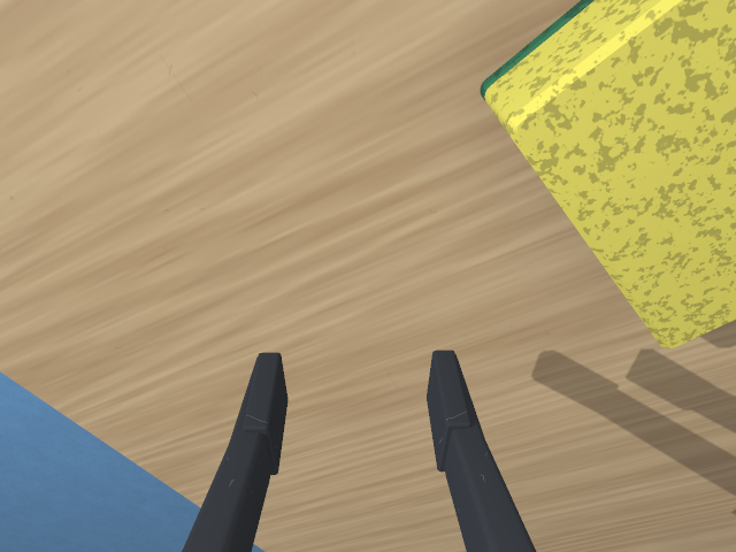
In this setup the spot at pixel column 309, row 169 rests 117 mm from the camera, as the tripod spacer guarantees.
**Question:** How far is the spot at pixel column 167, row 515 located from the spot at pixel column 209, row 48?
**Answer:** Around 1475 mm

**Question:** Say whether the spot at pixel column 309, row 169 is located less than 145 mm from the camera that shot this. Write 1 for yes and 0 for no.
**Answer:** 1

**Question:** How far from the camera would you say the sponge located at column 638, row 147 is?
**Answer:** Around 86 mm

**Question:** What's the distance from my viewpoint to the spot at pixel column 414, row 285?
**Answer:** Around 140 mm

